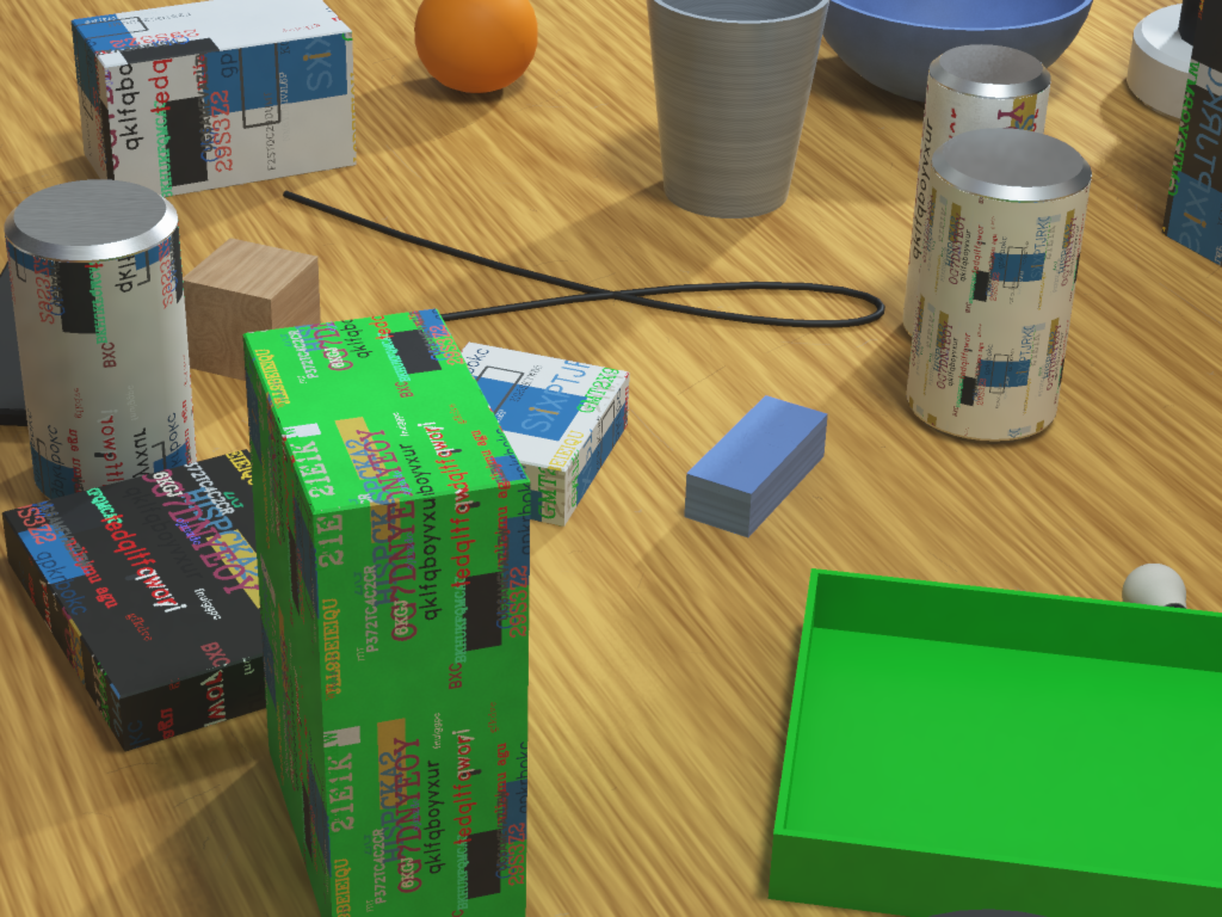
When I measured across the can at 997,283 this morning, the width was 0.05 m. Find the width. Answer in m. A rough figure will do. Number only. 0.05
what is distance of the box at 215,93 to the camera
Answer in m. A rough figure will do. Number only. 0.92
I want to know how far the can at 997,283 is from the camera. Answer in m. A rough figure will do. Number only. 0.76
